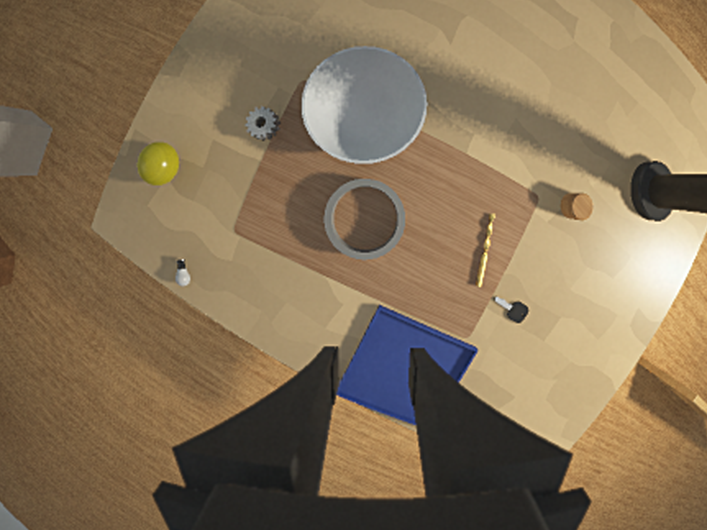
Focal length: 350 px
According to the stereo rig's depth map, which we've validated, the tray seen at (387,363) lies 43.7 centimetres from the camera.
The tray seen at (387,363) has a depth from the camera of 43.7 centimetres.
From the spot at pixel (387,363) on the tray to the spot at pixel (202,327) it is 90.6 centimetres.
